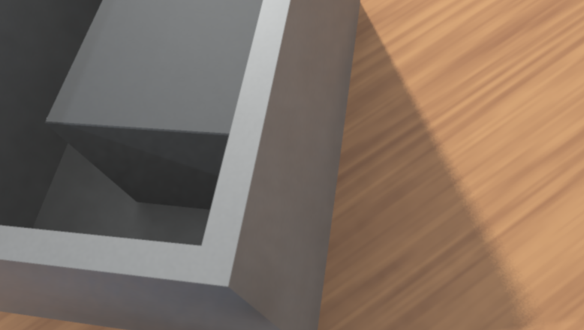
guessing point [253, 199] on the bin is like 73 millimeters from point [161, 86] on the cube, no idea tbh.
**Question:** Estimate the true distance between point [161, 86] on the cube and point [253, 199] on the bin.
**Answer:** 63 millimeters

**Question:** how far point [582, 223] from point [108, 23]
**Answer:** 155 millimeters

